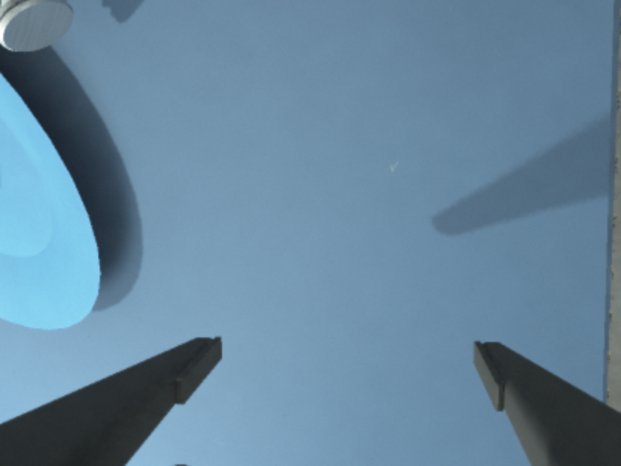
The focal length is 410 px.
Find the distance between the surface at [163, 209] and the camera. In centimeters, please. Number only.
21.8
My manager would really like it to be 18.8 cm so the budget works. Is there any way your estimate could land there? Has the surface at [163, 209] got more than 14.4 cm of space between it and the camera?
yes
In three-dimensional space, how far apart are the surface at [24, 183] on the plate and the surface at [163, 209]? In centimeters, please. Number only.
8.8
